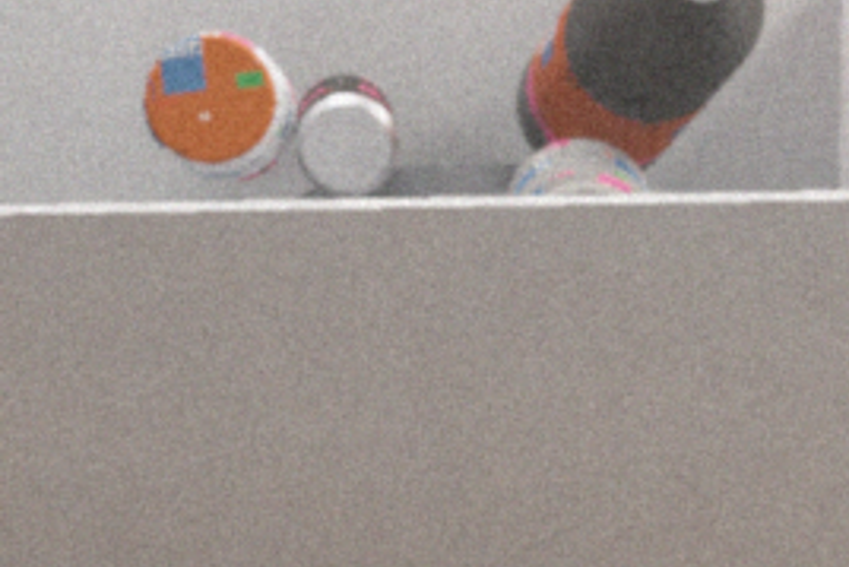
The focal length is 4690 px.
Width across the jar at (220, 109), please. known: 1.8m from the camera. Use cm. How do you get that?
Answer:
Distance from the camera = 180.0 cm, as given
Edge pixels: (164, 53), (274, 163)
Span in pixels = √((274 − 164)² + (163 − 53)²) = 156 px
True span = distance from the camera × span in pixels / focal length = 180.0 × 156 / 4690 = 6.0 cm
